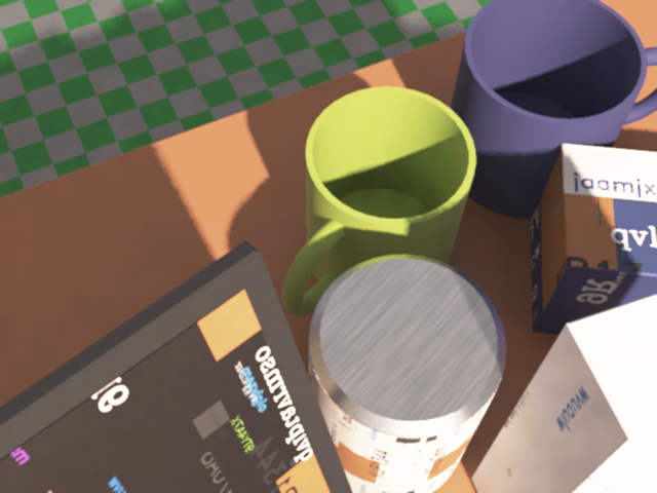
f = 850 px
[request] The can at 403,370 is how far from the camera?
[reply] 30.9cm.
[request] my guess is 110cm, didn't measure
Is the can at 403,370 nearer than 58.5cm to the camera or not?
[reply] Yep.
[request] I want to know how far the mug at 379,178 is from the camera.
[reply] 46.7cm.
